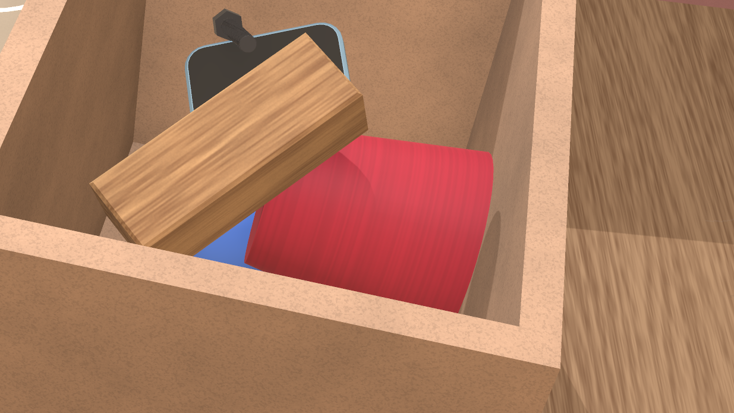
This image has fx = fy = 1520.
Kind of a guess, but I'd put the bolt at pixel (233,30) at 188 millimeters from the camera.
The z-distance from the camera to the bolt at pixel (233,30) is 680 millimeters.
